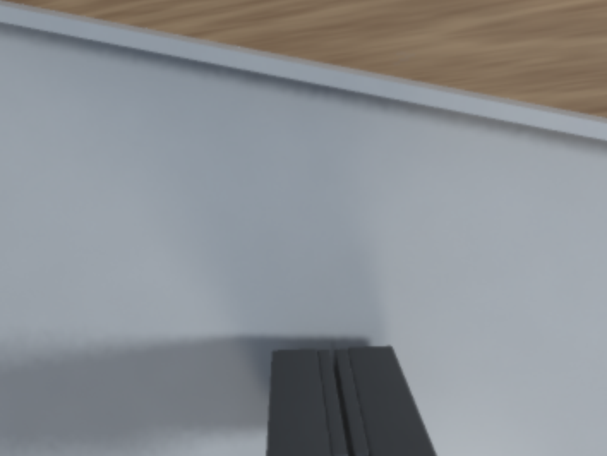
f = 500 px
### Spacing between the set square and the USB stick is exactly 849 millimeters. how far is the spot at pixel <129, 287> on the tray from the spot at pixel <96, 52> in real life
45 millimeters

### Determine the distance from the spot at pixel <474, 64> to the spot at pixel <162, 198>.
59 millimeters

